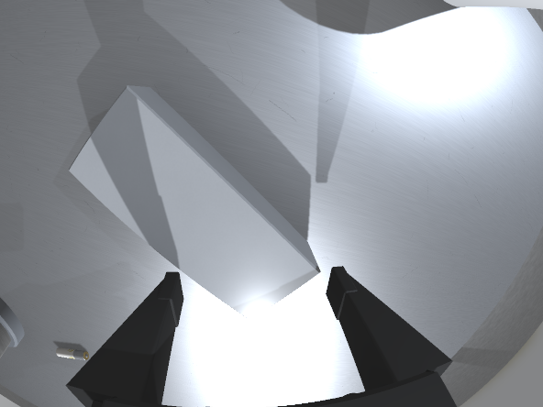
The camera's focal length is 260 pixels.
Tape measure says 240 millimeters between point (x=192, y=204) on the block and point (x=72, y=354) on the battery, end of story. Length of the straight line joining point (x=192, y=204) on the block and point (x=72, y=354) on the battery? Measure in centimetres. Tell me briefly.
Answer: It comes to 24 cm.
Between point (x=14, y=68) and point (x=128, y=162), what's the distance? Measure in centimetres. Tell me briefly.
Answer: 12.3 cm
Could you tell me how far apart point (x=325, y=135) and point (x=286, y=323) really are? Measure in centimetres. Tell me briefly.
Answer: I get 14.1 cm.
